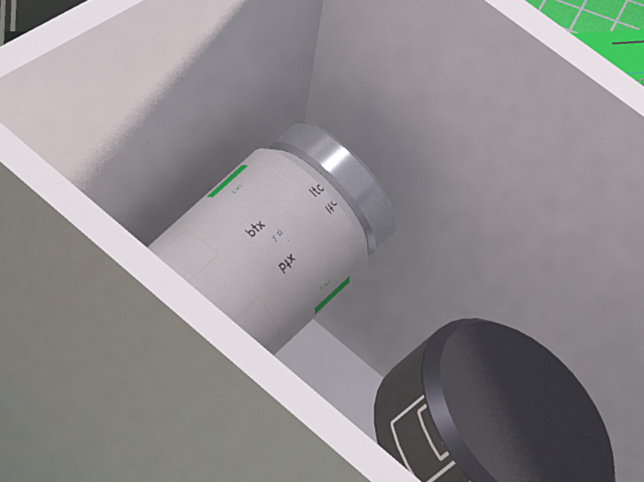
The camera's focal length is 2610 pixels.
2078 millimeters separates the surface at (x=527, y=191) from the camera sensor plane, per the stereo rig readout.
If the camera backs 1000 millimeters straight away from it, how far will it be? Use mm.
3078 millimeters

